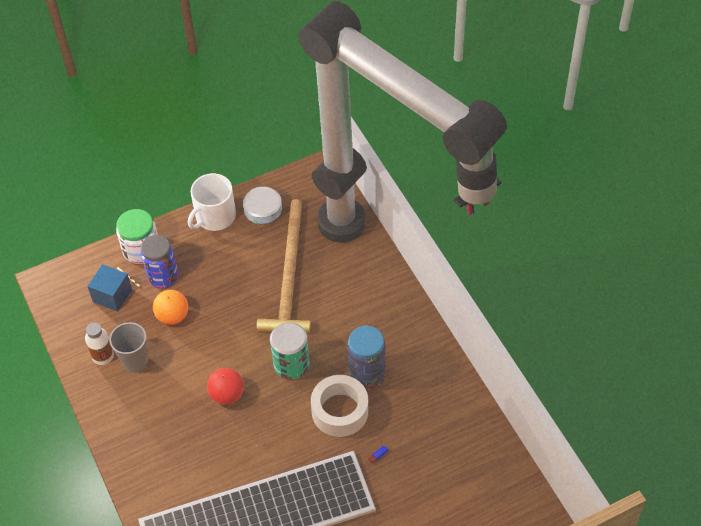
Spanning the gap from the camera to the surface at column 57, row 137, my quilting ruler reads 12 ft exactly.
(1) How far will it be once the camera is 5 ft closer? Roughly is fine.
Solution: 7 ft
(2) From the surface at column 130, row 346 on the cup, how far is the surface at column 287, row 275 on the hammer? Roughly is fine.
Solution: 1 ft
